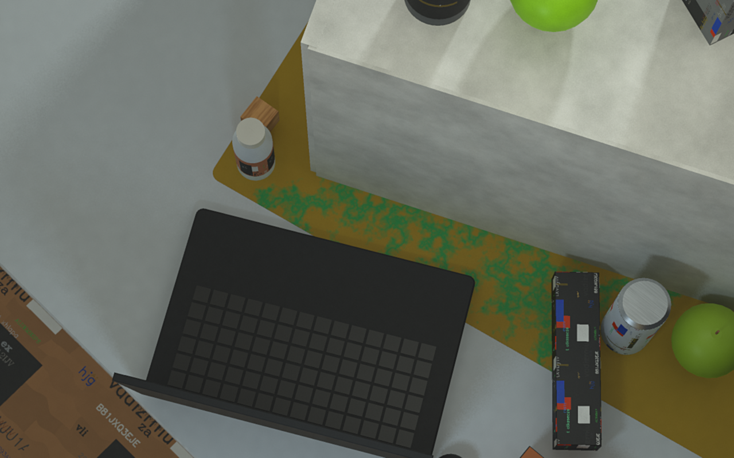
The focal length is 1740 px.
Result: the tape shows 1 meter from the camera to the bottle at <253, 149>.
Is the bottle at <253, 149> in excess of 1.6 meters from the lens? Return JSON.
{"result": false}
